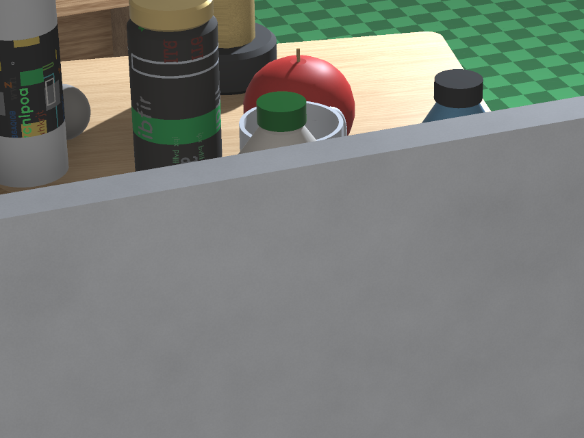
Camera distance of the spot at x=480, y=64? around 121.8 inches
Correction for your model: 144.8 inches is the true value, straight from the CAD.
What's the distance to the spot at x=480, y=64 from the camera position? 144.8 inches
